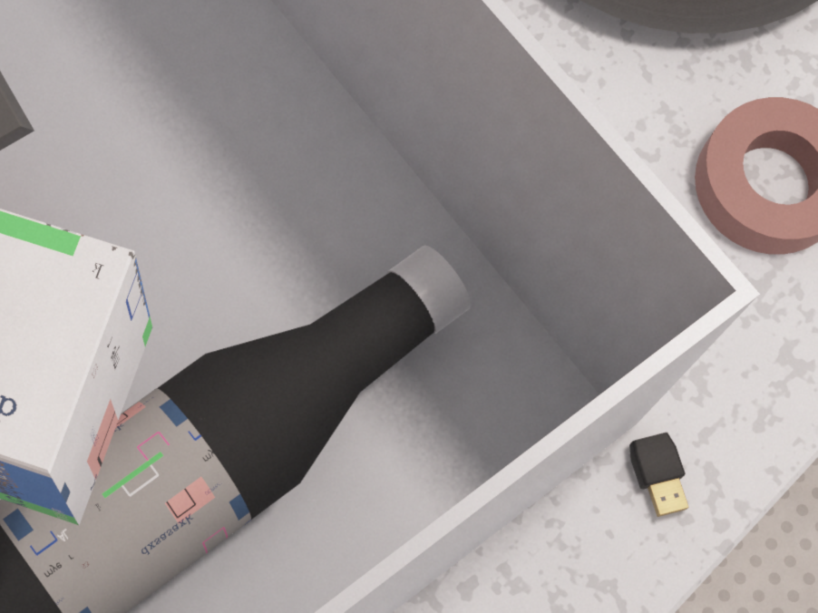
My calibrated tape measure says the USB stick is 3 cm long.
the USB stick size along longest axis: 3 cm
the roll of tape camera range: 70 cm
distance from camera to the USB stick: 67 cm
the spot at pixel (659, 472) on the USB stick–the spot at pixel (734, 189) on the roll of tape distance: 12 cm
